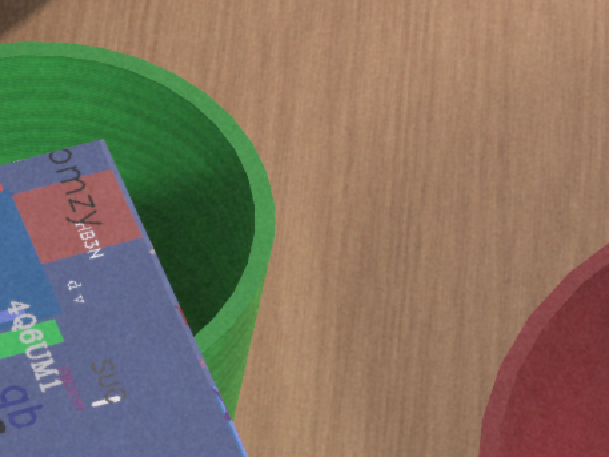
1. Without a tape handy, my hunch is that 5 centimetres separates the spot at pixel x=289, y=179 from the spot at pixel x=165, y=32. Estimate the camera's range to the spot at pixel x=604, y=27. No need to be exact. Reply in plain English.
Approximately 70 centimetres.
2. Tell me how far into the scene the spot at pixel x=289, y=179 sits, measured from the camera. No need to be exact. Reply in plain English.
Maybe 68 centimetres.
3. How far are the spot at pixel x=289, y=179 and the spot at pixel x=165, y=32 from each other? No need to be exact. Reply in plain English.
Somewhere around 4 centimetres.
